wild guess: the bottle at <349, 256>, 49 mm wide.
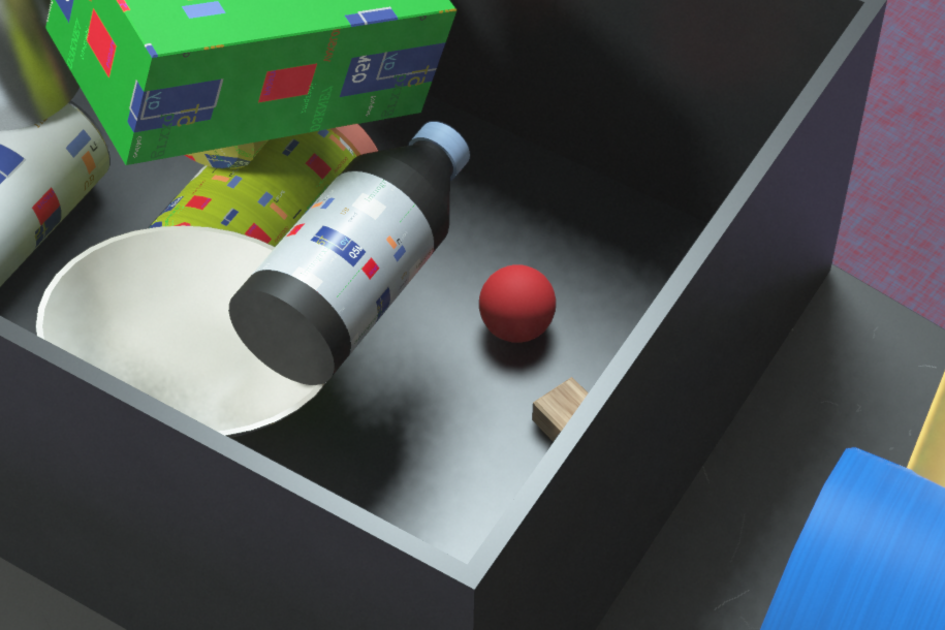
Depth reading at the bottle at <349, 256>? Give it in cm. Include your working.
Actual span ≈ 6.1 cm
Edges: (312, 206), (405, 286)
Apparent span = √((405 - 312)² + (286 - 206)²) = 123 px
Focal length ≈ 2390 px
Depth = focal length × actual span / apparent span = 2390 × 6.1 / 123 = 118.5 cm
